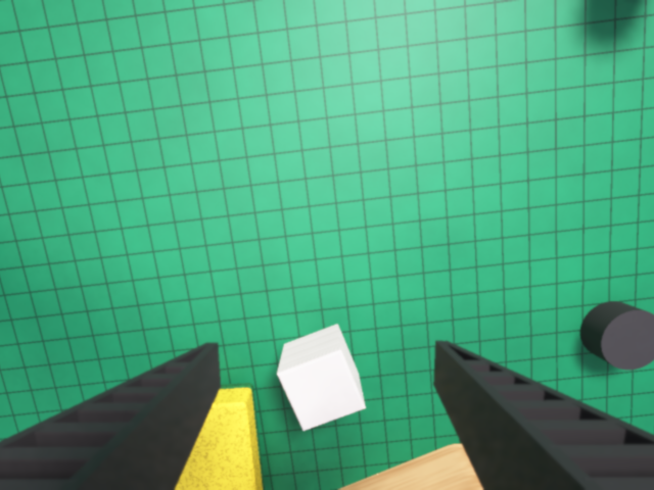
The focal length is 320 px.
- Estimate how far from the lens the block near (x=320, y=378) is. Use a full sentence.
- The camera is separated from the block near (x=320, y=378) by 218 mm.
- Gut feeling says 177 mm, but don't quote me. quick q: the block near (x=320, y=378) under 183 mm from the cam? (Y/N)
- N
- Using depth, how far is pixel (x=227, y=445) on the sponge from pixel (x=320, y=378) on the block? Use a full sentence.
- Between pixel (x=227, y=445) on the sponge and pixel (x=320, y=378) on the block, the distance is 99 mm.
